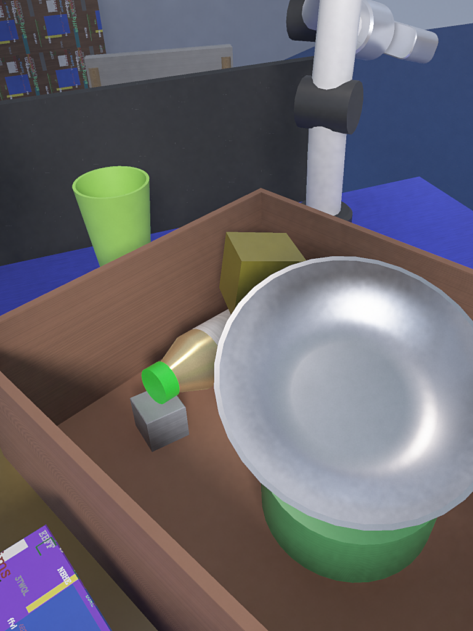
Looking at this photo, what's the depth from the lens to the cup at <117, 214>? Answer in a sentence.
It's 23 inches away.
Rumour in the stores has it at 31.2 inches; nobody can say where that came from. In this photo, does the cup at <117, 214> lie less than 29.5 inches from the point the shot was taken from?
Yes.
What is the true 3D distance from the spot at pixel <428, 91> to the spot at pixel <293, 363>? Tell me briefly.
Around 162 inches, point to point.
